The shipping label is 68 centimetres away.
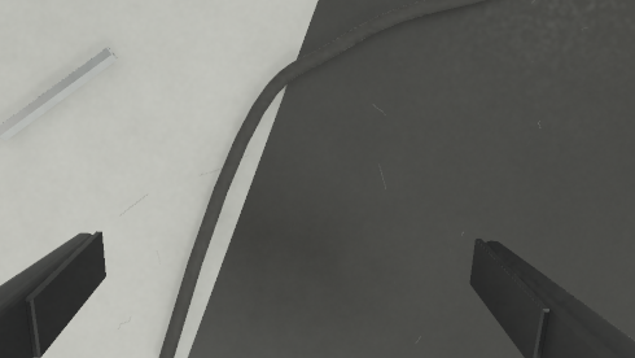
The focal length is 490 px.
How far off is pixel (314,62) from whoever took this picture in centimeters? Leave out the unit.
22.9
